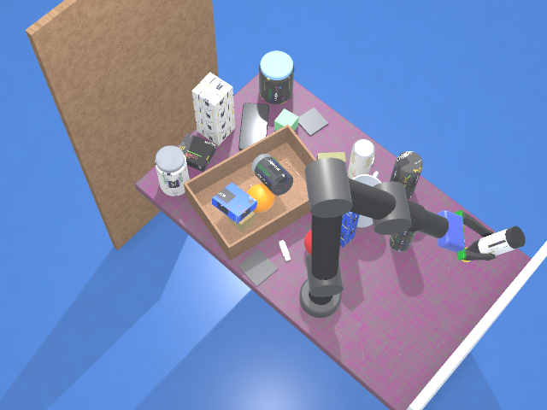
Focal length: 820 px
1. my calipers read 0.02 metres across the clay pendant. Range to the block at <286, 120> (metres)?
2.07 metres
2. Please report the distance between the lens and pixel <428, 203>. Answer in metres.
2.02 metres
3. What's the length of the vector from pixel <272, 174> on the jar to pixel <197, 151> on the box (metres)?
0.23 metres
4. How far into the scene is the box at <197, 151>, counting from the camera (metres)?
2.05 metres
